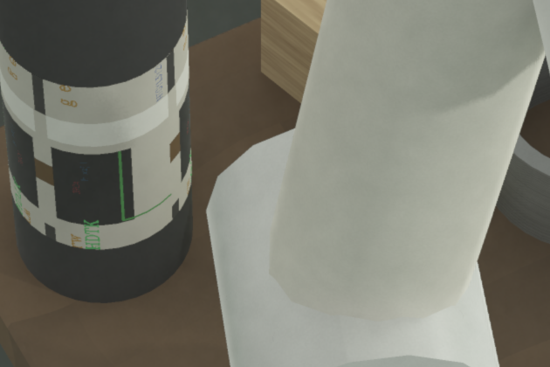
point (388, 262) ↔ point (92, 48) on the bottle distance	19 cm
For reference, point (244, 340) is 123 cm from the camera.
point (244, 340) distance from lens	123 cm
